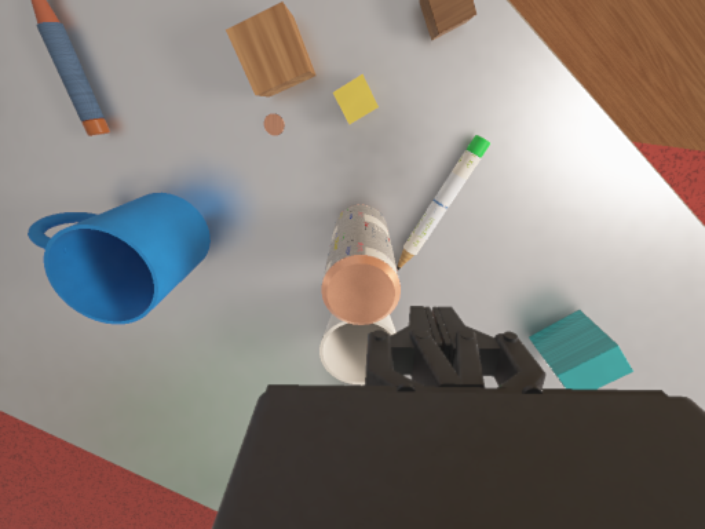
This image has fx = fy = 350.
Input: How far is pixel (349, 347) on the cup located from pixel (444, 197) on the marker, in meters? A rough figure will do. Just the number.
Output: 0.17
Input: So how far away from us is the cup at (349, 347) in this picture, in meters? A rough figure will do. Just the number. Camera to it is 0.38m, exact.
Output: 0.38
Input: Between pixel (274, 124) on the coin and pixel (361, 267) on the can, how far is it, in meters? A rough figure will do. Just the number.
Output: 0.19
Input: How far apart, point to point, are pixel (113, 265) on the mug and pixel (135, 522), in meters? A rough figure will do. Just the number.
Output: 2.72
